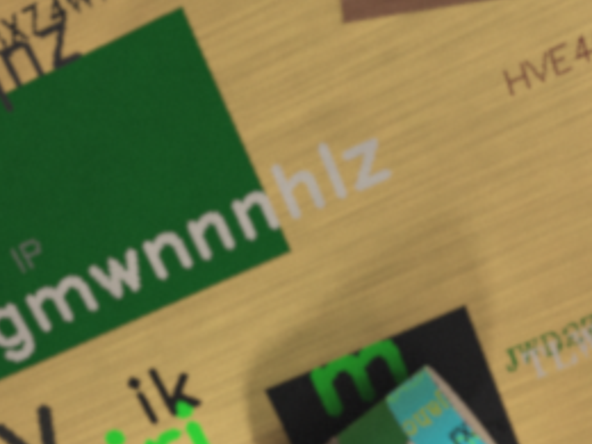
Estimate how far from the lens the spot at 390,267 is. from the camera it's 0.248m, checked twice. 0.248m.
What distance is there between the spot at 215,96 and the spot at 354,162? Roughly 0.04m.
